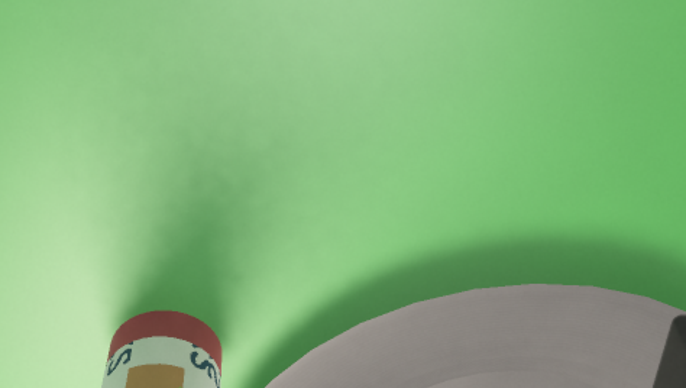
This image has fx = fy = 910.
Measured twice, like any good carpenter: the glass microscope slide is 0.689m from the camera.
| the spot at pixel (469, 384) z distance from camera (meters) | 0.375 |
